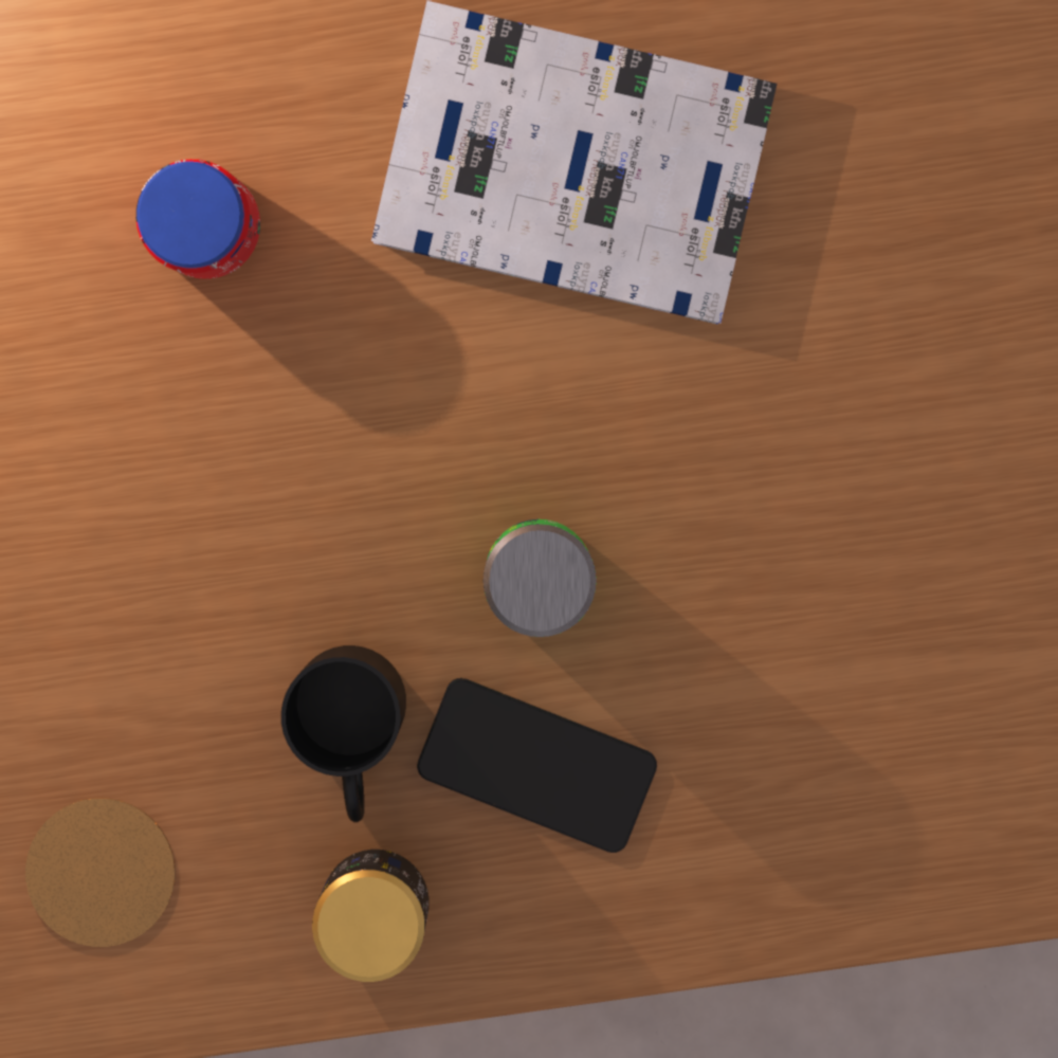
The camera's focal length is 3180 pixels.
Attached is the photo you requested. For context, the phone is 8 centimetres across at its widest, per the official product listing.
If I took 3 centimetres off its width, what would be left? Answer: Going by the figure you gave, it's 5 centimetres.
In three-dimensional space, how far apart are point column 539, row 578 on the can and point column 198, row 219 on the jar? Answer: Taking depth into account, point column 539, row 578 on the can and point column 198, row 219 on the jar are 35 centimetres apart.
